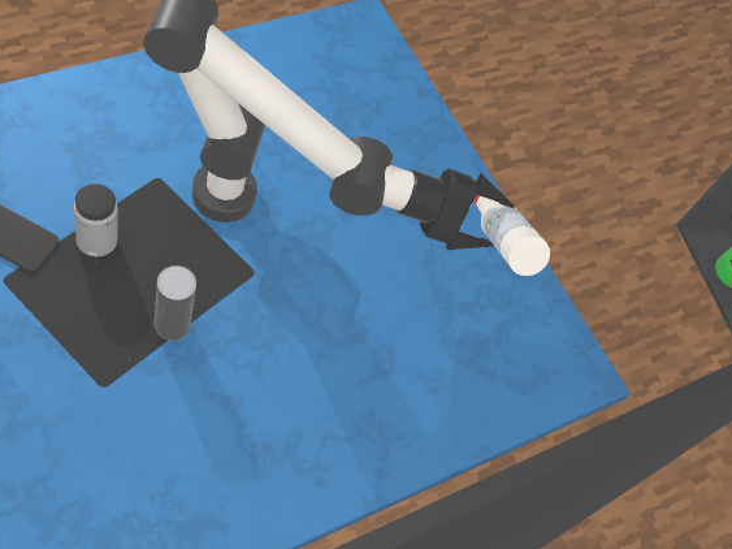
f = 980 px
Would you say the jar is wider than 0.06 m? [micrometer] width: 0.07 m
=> Yep
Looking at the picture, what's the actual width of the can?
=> 0.06 m
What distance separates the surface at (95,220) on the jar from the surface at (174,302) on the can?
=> 0.21 m
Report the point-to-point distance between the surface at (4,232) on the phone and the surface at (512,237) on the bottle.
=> 0.9 m
